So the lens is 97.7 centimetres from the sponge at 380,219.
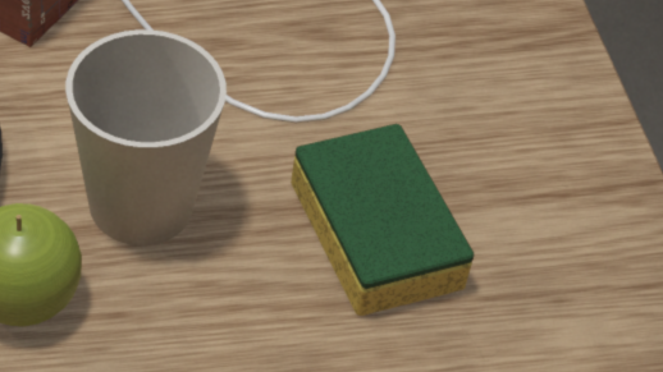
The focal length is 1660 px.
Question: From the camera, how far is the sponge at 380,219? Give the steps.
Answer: Depth ≈ 97.7 cm (as stated)
There's nothing to calculate: the depth is 97.7 cm.
